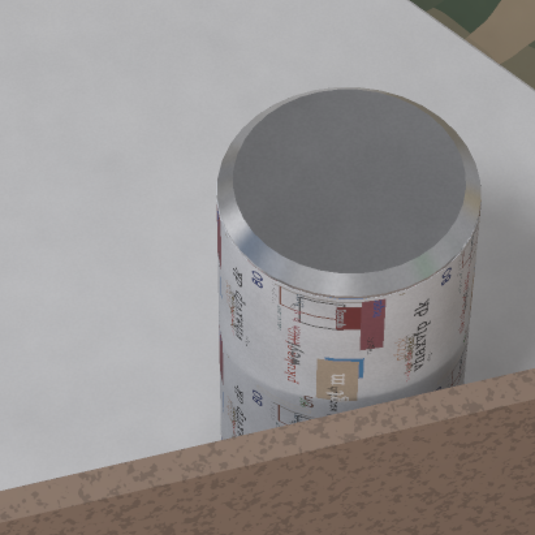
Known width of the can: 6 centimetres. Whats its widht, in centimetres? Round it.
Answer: 6 centimetres
